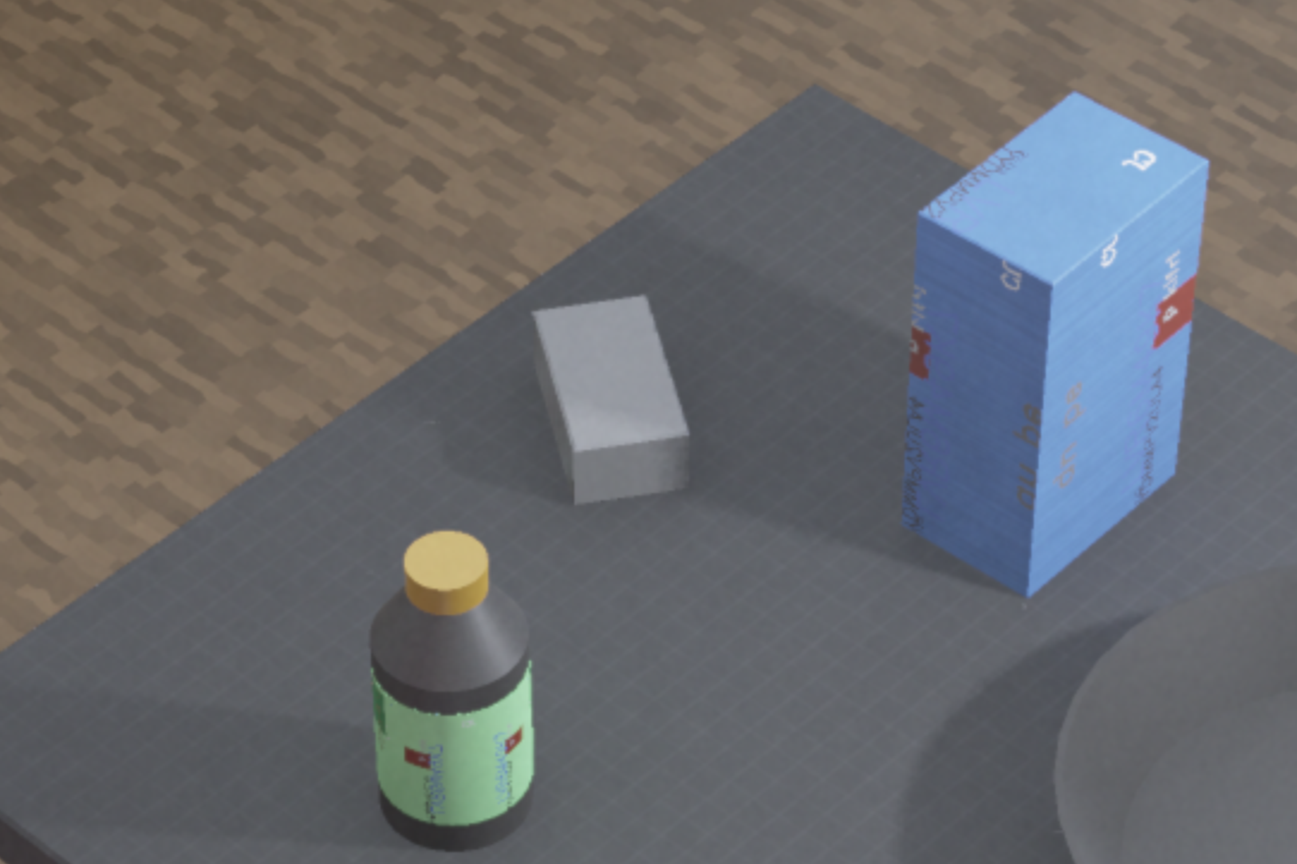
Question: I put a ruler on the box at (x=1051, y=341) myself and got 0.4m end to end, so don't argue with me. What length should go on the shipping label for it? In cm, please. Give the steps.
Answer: Real span = 40.0 cm (given)
So the length is 40.0 cm.
